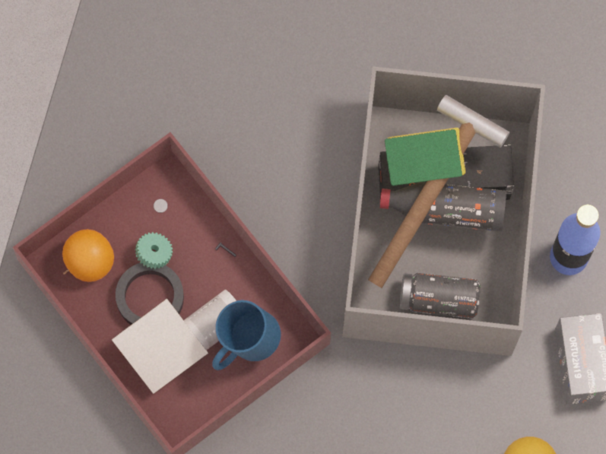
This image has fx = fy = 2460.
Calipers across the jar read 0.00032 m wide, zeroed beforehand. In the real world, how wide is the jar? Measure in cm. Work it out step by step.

0.00032 m can't be right, so I'll go by the picture.
Distance from the camera ≈ 372.5 cm
Edges: (438, 314), (442, 275)
Apparent size = sqrt((442 - 438)^2 + (314 - 275)^2) = 39 px
True size = distance from the camera * apparent size / focal length = 372.5 * 39 / 2460 = 5.9 cm
